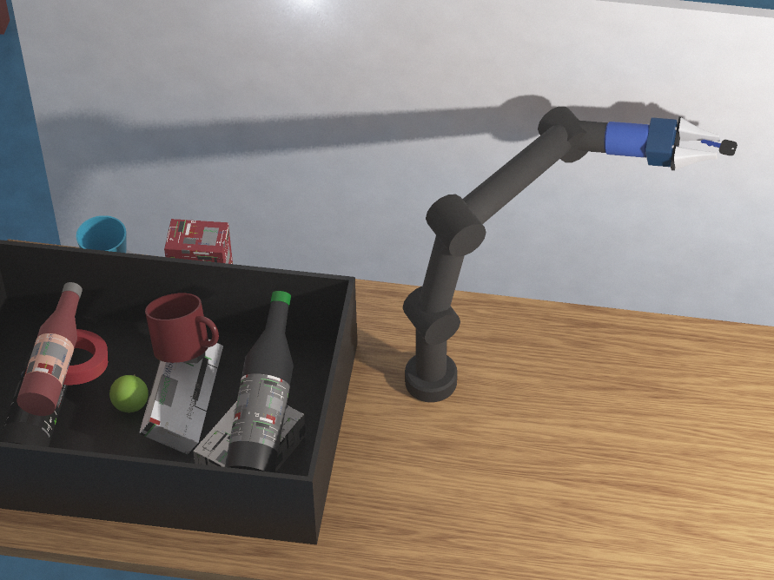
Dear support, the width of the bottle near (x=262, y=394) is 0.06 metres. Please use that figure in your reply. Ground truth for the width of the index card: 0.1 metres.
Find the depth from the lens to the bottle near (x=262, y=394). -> 2.5 metres.
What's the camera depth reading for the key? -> 2.66 metres.
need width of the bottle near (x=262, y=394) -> 0.06 metres.
